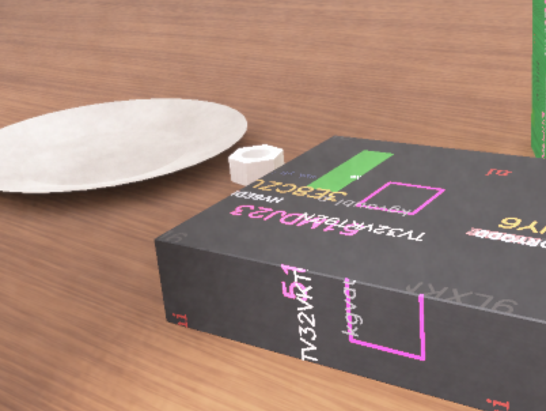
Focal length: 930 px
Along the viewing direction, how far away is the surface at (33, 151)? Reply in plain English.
The surface at (33, 151) sits about 864mm away.
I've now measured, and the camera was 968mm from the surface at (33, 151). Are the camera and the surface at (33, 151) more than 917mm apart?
yes
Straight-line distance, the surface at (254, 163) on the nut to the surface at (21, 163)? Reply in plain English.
Straight line: 267mm.
